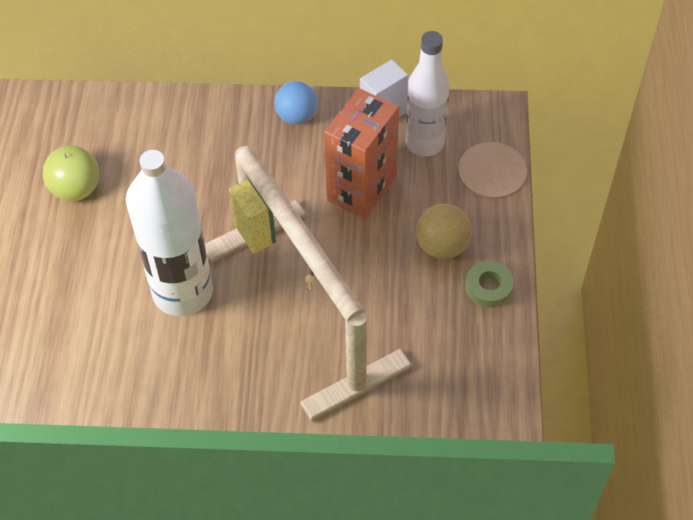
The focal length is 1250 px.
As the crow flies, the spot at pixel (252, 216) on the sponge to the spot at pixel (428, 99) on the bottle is 0.3 m.
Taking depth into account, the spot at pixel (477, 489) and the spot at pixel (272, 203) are 0.5 m apart.
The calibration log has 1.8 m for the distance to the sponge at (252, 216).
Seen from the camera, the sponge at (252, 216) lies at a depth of 1.8 m.
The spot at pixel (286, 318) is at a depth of 1.9 m.
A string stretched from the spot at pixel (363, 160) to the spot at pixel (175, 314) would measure 0.4 m.
